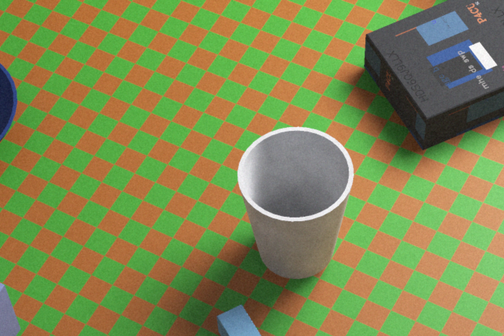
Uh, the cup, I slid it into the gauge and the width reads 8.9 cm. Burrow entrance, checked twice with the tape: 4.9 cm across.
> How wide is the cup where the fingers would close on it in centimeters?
8.9 centimetres
